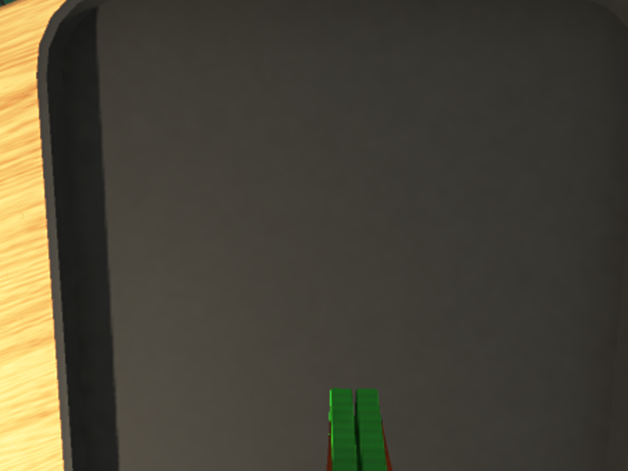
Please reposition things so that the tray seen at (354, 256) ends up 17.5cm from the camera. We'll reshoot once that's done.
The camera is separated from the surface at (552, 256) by 36.1cm.
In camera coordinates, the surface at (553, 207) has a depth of 35.7cm.
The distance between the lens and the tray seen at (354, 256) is 35.7cm.
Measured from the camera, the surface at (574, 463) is 38cm away.
